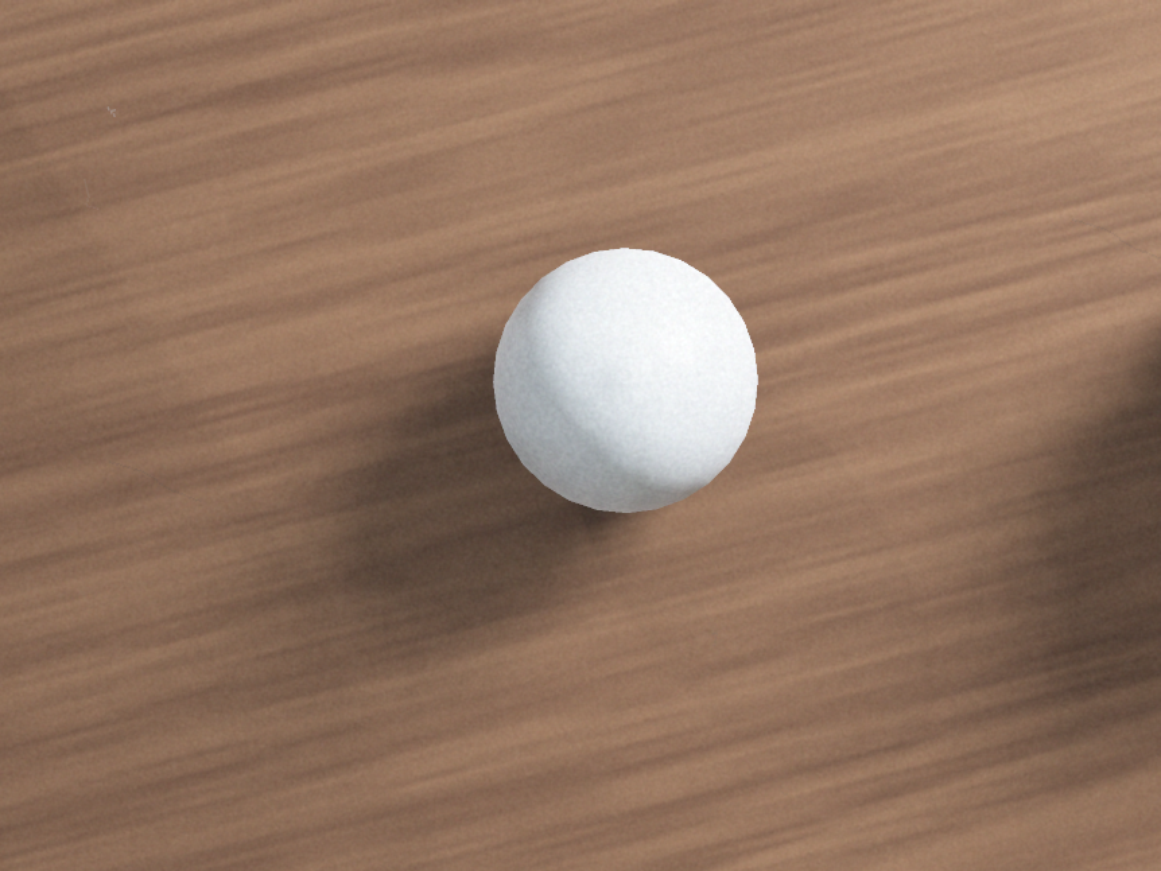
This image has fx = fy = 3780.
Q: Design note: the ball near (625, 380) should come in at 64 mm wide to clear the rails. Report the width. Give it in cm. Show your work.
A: Depth: about 56.1 cm
Endpoints: (533, 288), (718, 473)
Size in the image = sqrt((718 - 533)^2 + (473 - 288)^2) = 262 px
Real size = depth * size in the image / focal length = 56.1 * 262 / 3780 = 3.9 cm
